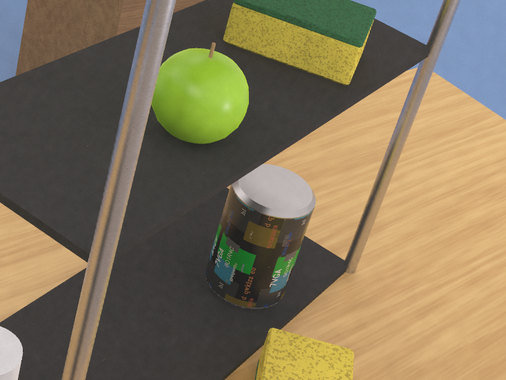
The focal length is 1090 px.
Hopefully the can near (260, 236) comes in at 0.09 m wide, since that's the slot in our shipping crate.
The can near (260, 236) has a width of 0.07 m.
